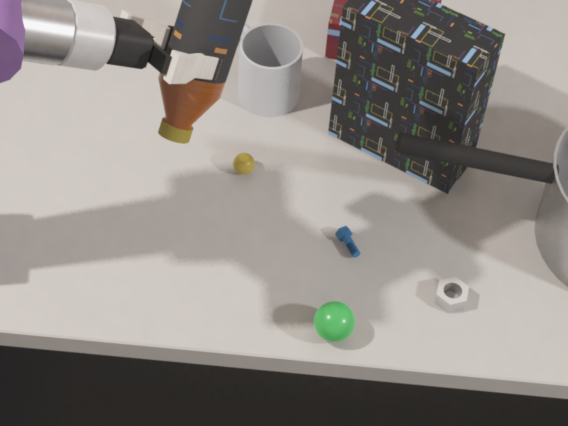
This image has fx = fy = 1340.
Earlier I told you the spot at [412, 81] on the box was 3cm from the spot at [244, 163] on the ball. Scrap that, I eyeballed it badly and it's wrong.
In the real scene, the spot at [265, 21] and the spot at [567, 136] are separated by 42.7cm, point to point.
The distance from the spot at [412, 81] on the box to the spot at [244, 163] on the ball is 21.5cm.
